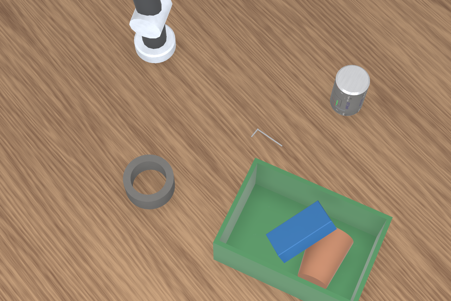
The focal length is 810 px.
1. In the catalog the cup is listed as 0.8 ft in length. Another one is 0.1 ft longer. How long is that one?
0.9 ft.
